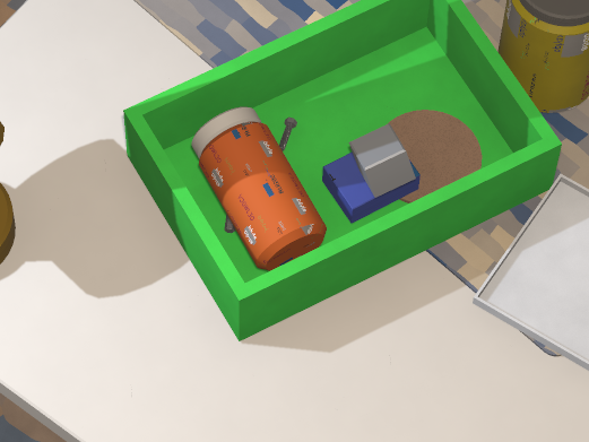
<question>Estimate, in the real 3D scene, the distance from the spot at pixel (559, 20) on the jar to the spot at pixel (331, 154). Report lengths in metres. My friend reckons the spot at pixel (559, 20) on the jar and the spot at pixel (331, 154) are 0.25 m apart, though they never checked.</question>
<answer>0.23 m</answer>
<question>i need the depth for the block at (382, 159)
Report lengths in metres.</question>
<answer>2.01 m</answer>
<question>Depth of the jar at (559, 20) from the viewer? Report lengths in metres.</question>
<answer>2 m</answer>
